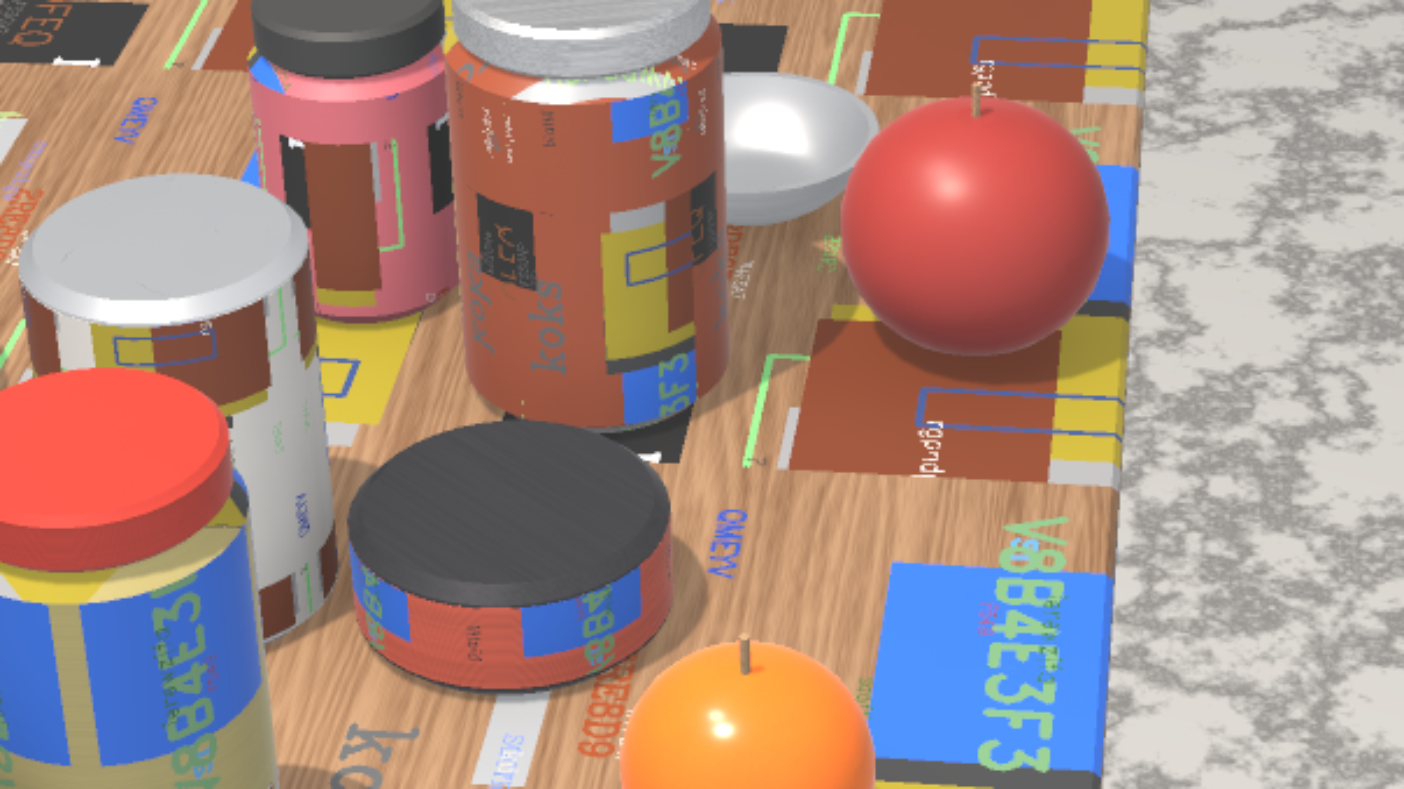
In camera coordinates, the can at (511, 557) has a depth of 93 centimeters.
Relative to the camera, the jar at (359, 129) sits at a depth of 106.1 centimeters.
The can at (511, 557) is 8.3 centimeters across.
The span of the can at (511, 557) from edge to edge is 8.3 centimeters.
